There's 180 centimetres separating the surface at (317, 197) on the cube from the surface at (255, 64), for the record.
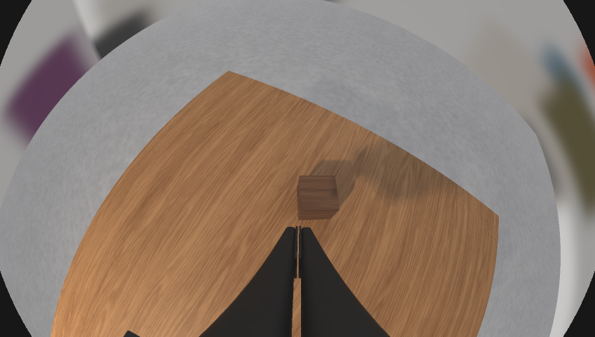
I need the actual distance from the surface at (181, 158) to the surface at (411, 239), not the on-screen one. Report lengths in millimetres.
Approx. 328 millimeters
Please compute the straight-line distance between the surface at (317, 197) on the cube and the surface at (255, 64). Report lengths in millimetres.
1800 millimeters
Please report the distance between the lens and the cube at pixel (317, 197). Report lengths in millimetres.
Approx. 191 millimeters
